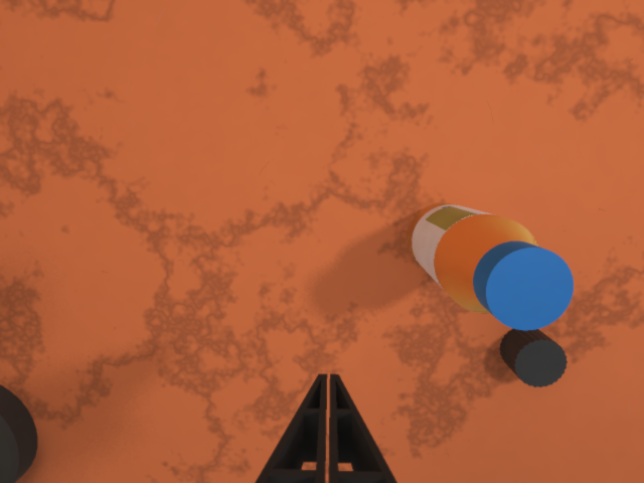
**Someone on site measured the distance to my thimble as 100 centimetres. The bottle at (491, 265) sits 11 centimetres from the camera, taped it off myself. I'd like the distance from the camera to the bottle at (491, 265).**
11 centimetres

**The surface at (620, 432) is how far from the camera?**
About 21 centimetres

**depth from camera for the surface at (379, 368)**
About 21 centimetres

